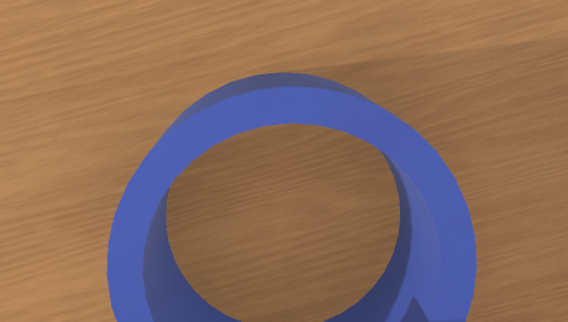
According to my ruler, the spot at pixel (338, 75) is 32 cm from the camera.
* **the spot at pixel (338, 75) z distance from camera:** 32 cm
